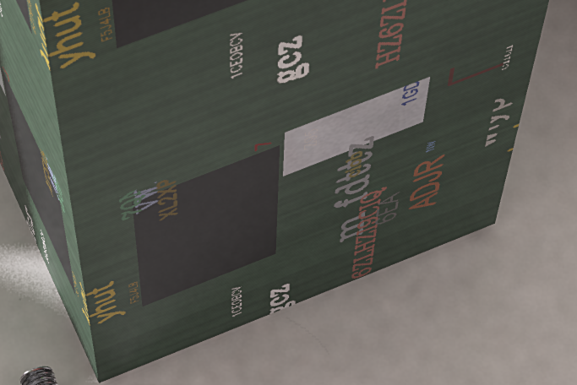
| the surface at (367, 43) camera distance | 273 millimetres. |
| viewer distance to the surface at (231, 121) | 274 millimetres. |
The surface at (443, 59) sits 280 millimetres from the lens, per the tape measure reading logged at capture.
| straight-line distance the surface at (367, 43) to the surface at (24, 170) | 69 millimetres. |
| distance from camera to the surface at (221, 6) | 243 millimetres. |
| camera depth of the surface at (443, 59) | 280 millimetres. |
